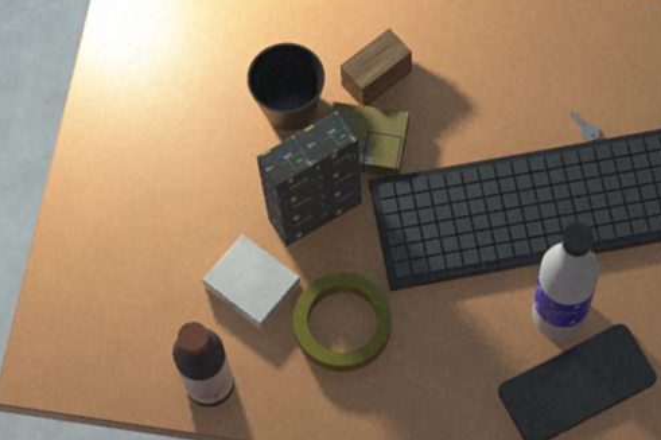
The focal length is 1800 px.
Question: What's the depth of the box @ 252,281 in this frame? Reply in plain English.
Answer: The camera is 1.95 metres from the box @ 252,281.

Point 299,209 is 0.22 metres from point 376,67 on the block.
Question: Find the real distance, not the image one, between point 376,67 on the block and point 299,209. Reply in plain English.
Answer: That's given as 0.22 metres.

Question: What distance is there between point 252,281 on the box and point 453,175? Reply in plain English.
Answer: I get 0.28 metres.

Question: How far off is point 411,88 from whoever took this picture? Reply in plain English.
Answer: Depth: 2.25 metres.

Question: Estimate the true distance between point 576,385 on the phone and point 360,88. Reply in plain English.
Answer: I get 0.45 metres.

